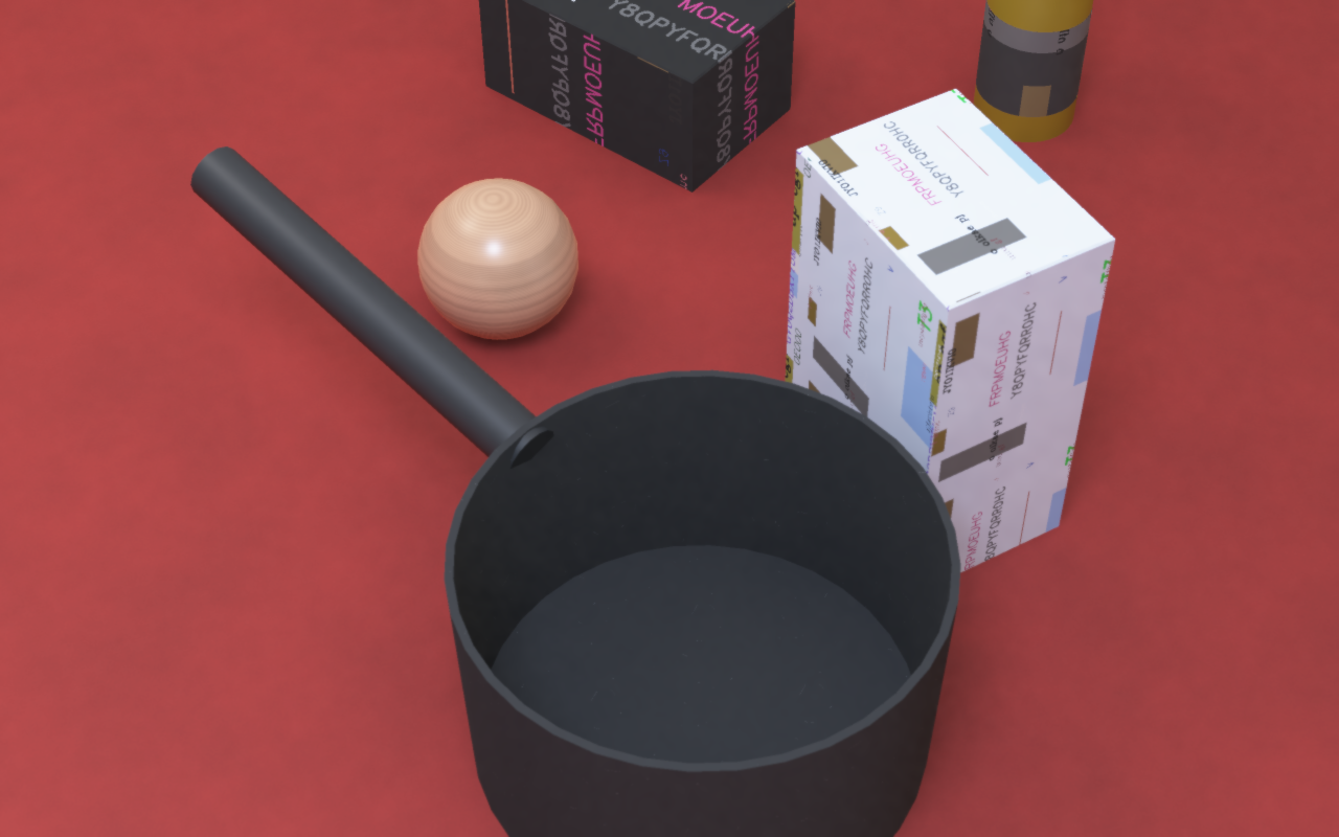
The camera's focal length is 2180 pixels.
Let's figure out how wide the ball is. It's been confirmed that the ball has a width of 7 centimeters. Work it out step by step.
Actual size = 7.0 cm (your figure)
Answer: 7.0 cm
